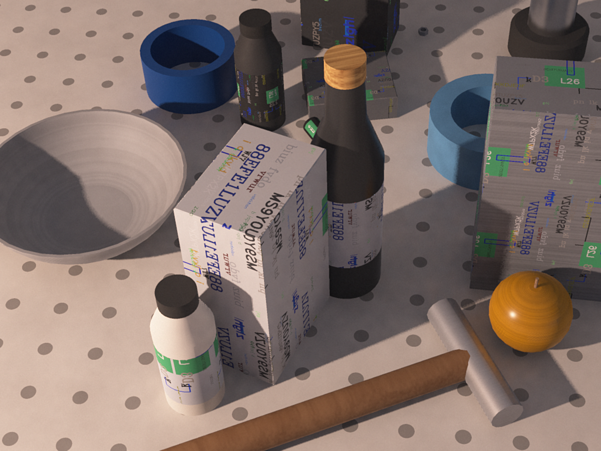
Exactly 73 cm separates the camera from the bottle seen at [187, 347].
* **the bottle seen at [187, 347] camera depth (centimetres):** 73
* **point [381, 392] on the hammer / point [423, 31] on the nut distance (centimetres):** 50
